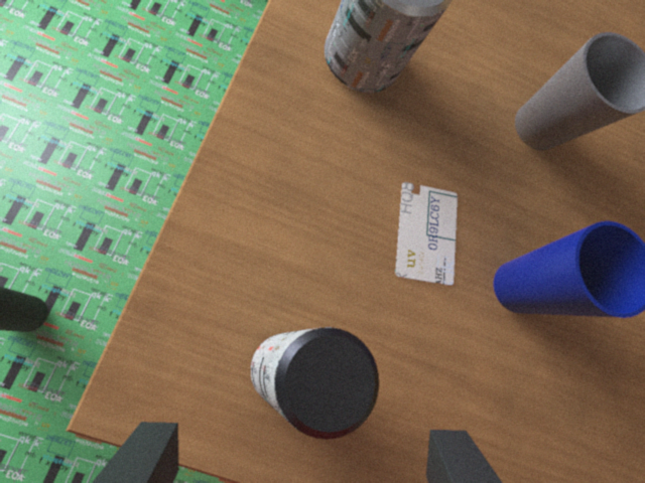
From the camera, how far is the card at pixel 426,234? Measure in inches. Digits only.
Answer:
15.8
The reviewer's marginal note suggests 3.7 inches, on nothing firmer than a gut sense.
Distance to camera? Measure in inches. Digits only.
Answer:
15.8
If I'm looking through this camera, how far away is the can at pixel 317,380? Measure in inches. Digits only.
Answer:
8.6
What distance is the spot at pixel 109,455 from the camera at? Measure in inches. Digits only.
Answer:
43.4
